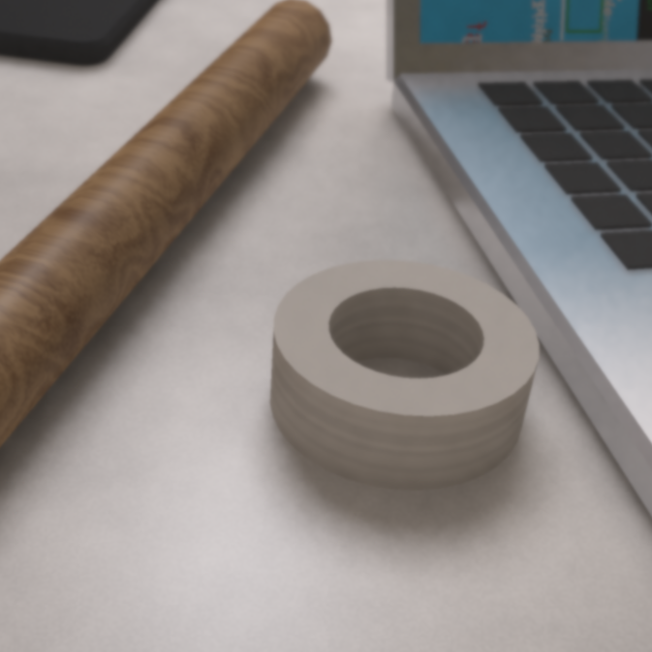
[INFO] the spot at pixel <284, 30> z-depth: 336 mm.
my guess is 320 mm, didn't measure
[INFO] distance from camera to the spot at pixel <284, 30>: 336 mm.
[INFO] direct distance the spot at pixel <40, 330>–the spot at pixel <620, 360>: 120 mm.
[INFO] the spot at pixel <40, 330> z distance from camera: 205 mm.
